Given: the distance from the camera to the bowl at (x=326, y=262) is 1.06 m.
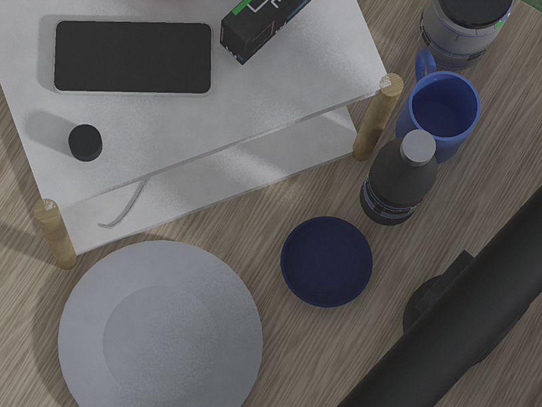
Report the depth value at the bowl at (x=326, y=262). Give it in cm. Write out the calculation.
Distance from the camera = 106.0 cm (from the question)
No estimate is needed, so the answer is 106.0 cm.
